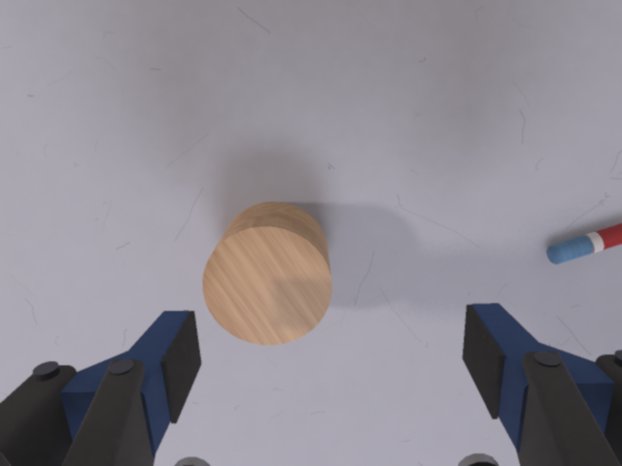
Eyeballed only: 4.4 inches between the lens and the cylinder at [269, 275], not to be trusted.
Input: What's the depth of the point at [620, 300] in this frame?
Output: 7 inches
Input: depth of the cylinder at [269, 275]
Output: 5.5 inches
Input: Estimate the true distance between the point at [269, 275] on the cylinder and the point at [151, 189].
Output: 2.3 inches
